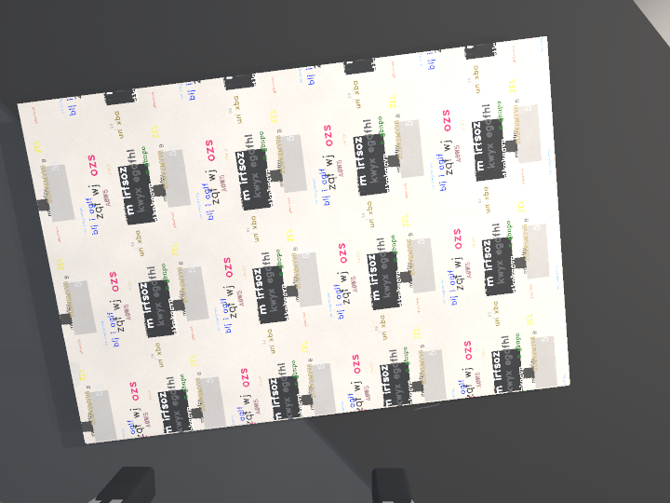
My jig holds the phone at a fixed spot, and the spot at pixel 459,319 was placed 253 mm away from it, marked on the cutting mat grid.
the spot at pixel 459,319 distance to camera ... 253 mm
